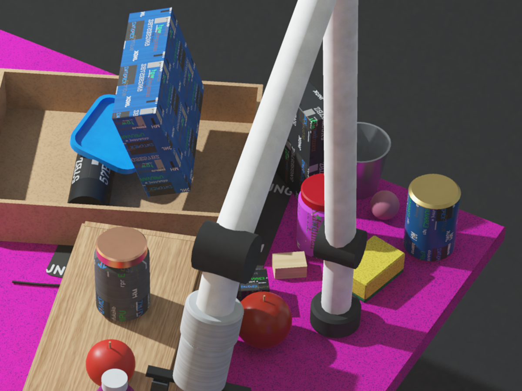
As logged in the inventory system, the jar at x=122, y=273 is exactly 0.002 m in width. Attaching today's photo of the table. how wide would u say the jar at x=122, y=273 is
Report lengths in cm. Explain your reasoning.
0.002 m can't be right, so I'll go by the picture.
Depth ≈ 257.0 cm
Edges: (95, 274), (149, 272)
Span in pixels = √((149 - 95)² + (274 - 272)²) = 54 px
Focal length ≈ 2070 px
Actual span = depth · span in pixels / focal length = 257.0 · 54 / 2070 = 6.7 cm
